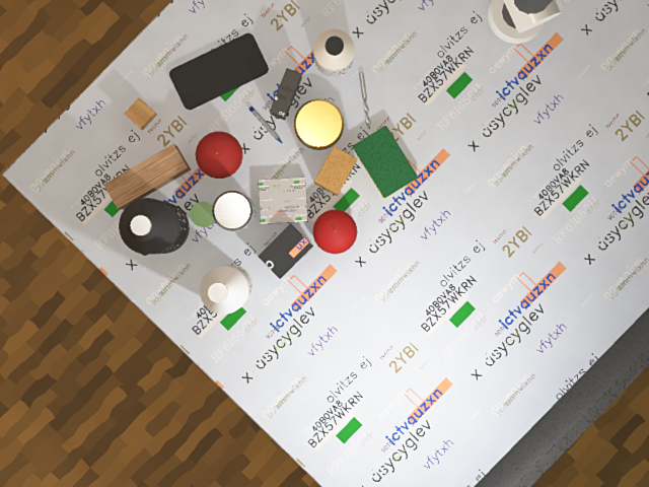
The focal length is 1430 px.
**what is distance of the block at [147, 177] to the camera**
2.39 m.

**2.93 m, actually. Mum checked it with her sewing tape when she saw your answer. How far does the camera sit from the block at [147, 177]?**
2.93 m.

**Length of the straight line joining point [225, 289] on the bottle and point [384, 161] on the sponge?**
0.53 m.

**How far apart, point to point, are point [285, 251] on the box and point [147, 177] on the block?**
0.32 m.

